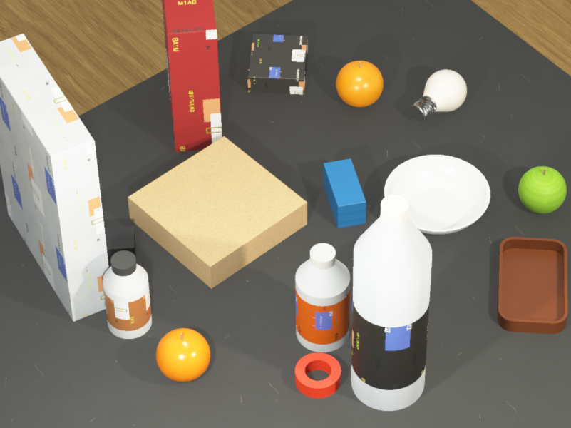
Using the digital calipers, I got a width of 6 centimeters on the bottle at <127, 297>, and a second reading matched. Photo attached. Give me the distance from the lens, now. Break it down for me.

Actual span = 6.0 cm (from the question)
Endpoints: (105, 297), (149, 292)
Span in pixels = sqrt((149 - 105)^2 + (297 - 292)^2) = 44 px
Focal length: about 2080 px
Distance from the camera = focal length * actual span / span in pixels = 2080 * 6.0 / 44 = 283.6 cm
